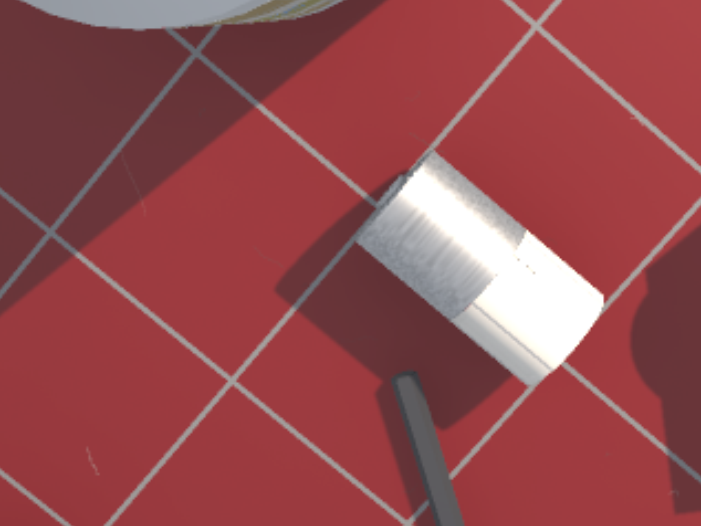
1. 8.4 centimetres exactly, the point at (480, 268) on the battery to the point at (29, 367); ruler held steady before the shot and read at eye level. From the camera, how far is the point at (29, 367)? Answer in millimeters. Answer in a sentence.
It's 240 mm away.
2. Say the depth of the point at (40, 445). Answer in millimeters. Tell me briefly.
242 mm.
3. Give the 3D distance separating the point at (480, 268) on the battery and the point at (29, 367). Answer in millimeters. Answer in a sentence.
I get 84 mm.
